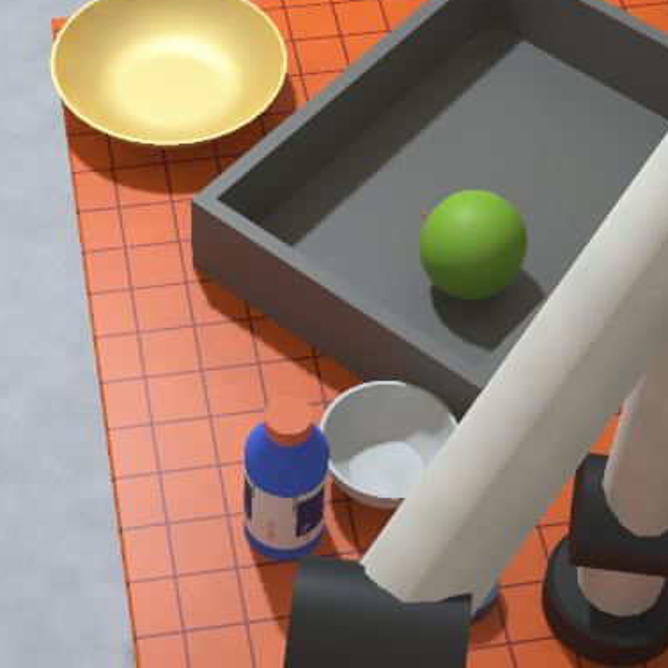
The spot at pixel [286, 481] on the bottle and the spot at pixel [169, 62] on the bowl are 48.7 centimetres apart.
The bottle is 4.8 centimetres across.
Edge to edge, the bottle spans 4.8 centimetres.
